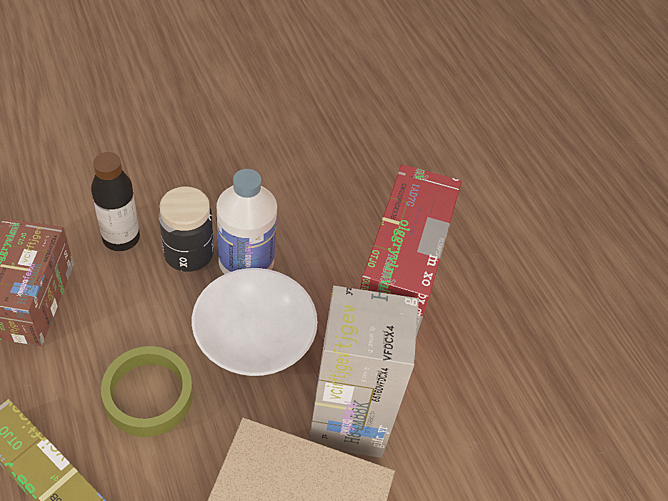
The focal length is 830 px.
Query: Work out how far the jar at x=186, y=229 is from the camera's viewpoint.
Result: 0.915 m.
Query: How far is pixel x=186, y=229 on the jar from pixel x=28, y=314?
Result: 0.192 m.
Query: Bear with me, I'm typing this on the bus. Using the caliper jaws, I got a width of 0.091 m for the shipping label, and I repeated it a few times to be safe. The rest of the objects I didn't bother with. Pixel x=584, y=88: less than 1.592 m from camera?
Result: Yes.
